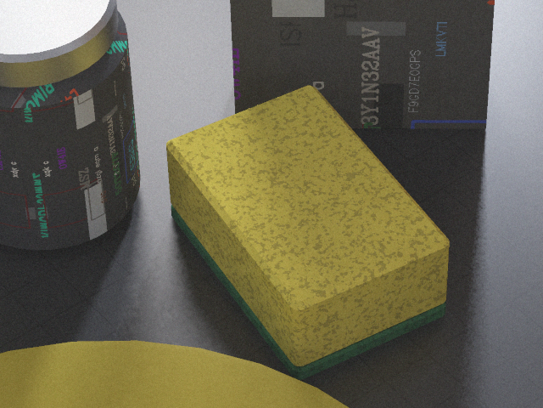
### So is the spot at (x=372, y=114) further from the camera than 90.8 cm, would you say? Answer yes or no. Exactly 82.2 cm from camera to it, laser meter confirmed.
no

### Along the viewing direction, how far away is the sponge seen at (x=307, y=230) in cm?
It's 73.6 cm away.

